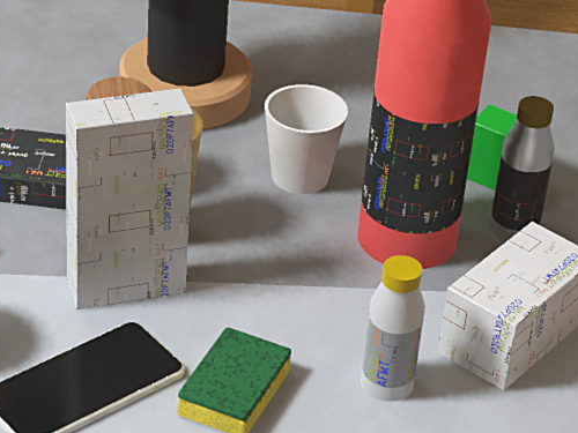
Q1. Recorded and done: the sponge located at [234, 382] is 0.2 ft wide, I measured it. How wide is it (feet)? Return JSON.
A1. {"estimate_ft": 0.2}

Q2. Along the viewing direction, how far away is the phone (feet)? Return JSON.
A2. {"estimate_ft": 4.9}

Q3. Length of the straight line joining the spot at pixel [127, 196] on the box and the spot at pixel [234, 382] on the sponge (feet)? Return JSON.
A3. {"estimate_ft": 0.6}

